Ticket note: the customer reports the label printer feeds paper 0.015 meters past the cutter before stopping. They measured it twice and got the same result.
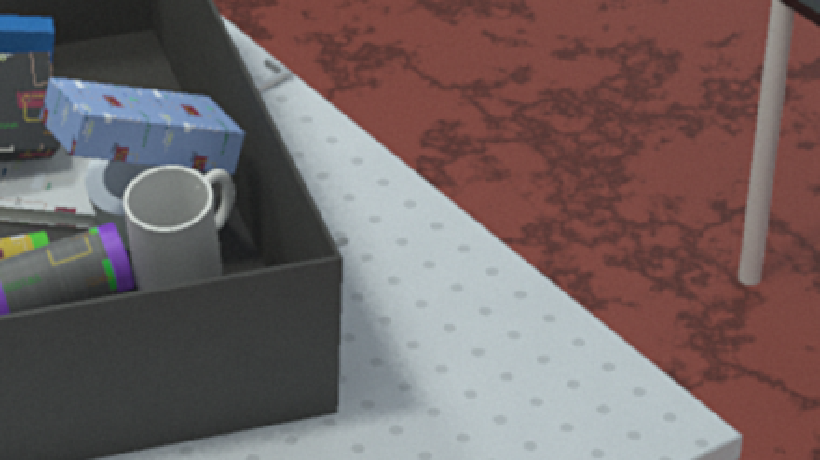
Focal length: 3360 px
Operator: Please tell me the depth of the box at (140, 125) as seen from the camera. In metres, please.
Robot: 2.91 meters or so.
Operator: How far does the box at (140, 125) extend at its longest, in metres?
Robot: It's 0.18 meters long.
